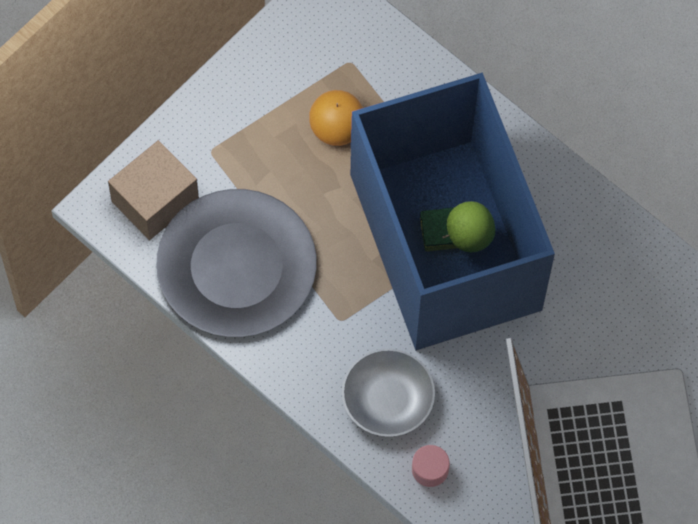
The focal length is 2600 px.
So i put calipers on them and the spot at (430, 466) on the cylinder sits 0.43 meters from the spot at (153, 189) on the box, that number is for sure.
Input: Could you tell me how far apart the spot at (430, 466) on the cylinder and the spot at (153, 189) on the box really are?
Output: 0.43 meters
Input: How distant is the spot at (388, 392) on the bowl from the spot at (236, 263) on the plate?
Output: Roughly 0.22 meters
